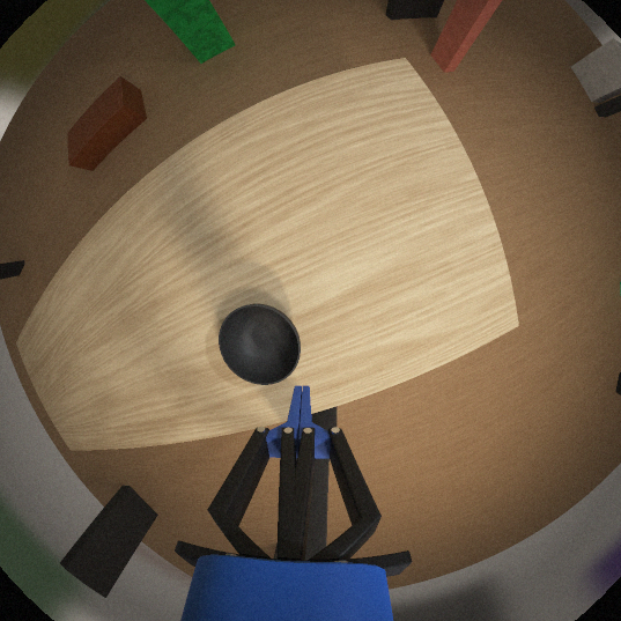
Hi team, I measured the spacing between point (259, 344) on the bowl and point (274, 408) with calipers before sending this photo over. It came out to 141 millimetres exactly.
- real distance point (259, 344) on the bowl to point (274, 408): 141 millimetres
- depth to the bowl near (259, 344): 442 millimetres
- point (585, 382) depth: 1065 millimetres
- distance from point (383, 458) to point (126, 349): 1448 millimetres
